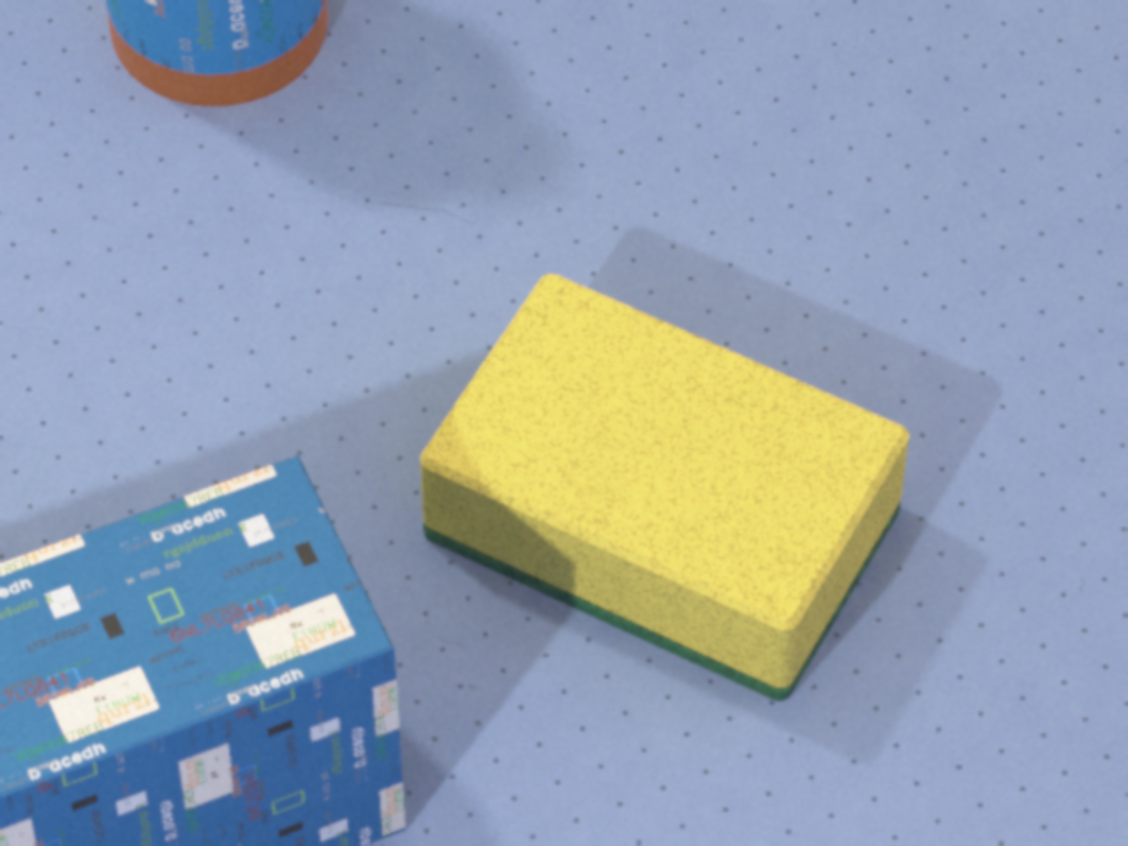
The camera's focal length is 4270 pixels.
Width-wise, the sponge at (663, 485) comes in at 3.1 in.
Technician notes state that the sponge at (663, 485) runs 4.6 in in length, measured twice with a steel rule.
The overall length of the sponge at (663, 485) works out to 4.6 in.
